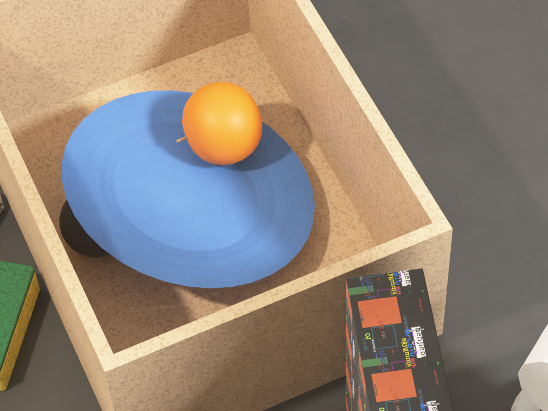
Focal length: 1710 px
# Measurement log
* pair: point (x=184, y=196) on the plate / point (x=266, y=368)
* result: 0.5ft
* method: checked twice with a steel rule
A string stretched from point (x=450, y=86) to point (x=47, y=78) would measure 1ft.
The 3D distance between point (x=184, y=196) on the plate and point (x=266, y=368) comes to 0.5ft.
